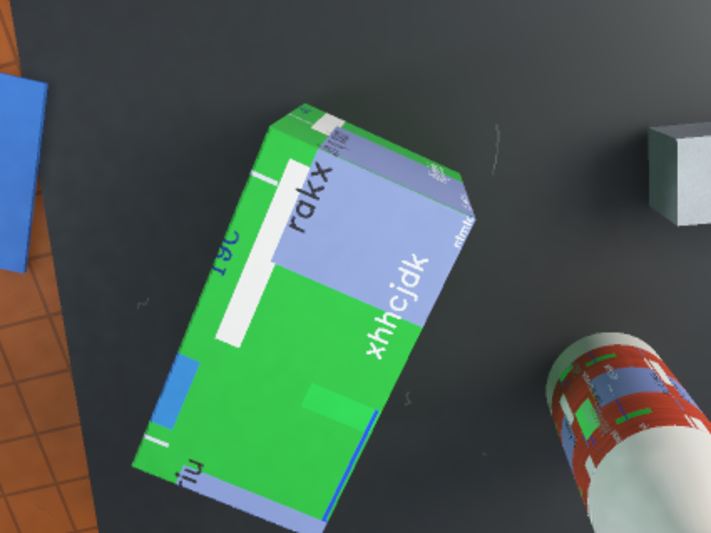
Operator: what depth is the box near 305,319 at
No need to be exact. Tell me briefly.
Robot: Approximately 10 inches.
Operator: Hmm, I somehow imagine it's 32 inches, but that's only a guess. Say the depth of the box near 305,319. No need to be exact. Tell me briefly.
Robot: 10 inches.
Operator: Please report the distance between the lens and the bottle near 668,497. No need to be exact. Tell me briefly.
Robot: Somewhere near 10 inches.
